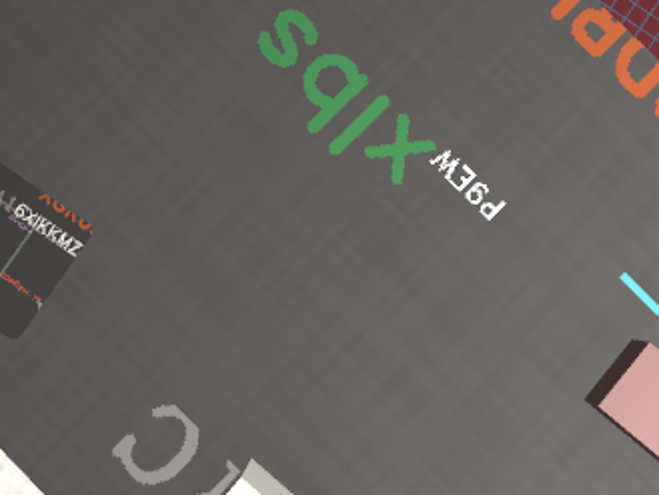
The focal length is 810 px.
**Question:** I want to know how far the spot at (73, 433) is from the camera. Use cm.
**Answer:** 32

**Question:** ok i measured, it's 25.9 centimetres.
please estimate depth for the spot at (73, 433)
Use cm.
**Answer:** 25.9

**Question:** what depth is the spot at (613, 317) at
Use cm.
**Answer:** 25.8

